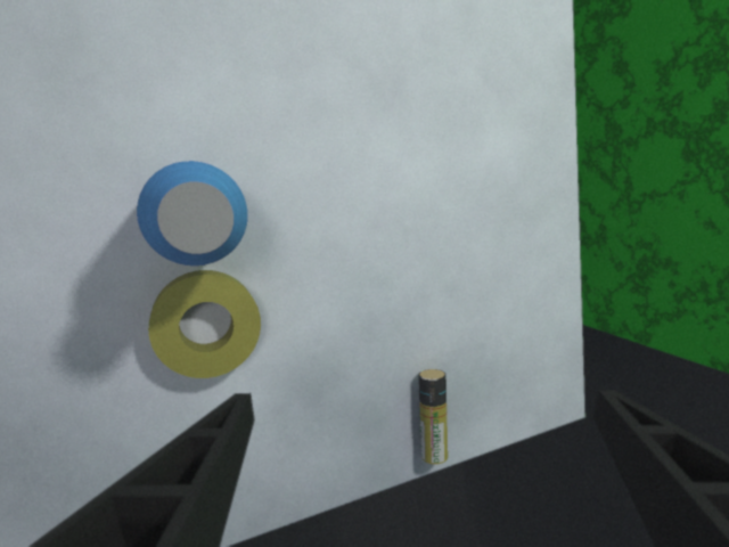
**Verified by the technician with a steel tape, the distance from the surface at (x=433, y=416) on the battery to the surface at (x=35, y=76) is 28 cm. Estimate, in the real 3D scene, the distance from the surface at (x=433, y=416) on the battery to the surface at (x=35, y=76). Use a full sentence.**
In the real scene, the surface at (x=433, y=416) on the battery and the surface at (x=35, y=76) are separated by 28 cm, point to point.

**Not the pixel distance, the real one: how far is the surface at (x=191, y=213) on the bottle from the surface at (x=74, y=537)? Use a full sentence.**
From the surface at (x=191, y=213) on the bottle to the surface at (x=74, y=537) it is 12.1 cm.

